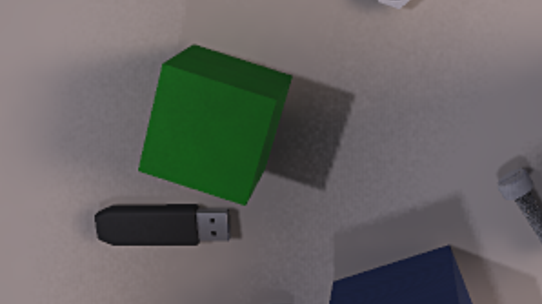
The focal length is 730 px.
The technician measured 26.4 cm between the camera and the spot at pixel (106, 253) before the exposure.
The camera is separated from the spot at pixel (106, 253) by 26.4 cm.
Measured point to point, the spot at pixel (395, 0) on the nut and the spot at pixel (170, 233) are 10.7 cm apart.
